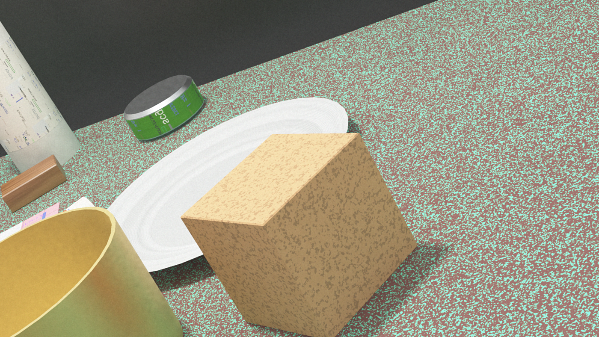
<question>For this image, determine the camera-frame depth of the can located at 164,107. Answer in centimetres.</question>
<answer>Roughly 109 cm.</answer>
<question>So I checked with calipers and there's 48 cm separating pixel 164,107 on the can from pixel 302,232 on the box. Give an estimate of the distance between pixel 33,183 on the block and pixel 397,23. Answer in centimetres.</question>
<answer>Roughly 40.4 cm.</answer>
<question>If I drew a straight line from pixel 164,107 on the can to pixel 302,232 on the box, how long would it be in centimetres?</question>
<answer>48 cm.</answer>
